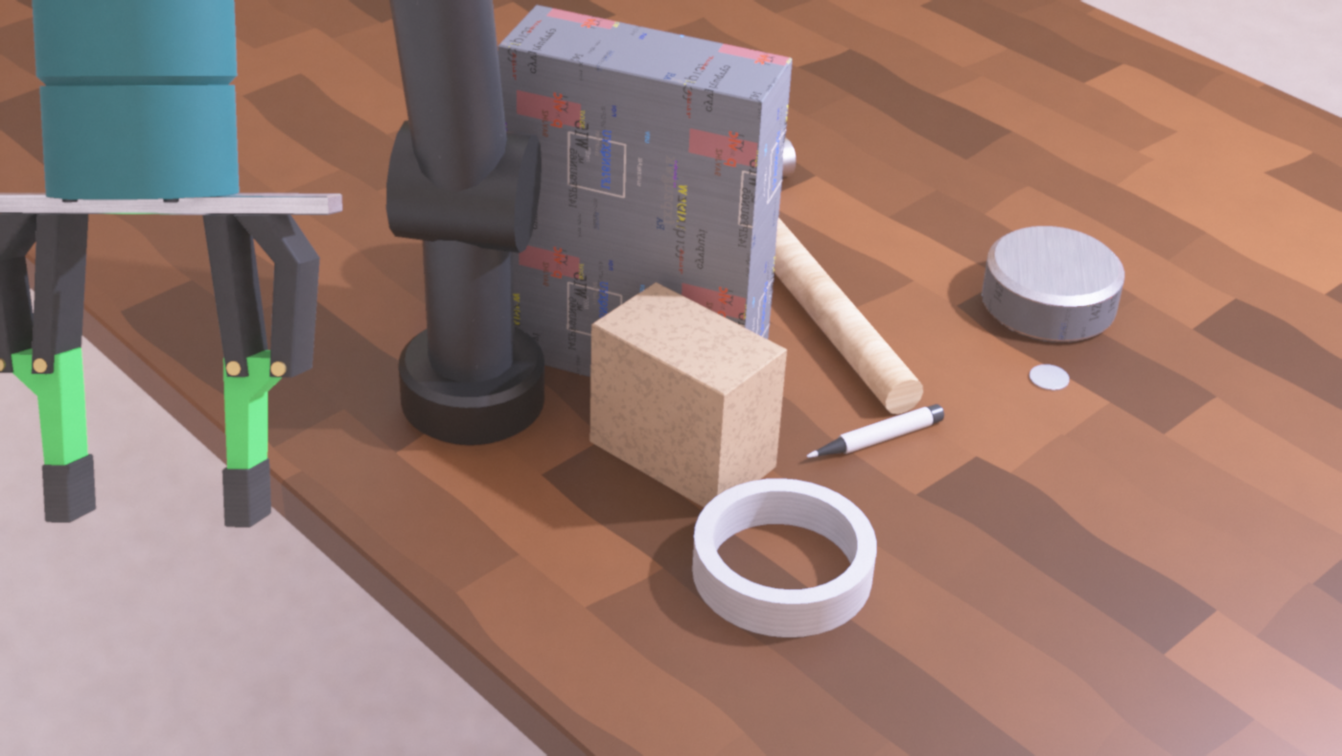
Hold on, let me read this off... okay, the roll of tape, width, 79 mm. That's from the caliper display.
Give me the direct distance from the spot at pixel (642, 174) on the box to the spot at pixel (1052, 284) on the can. about 245 mm
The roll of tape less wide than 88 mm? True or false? true
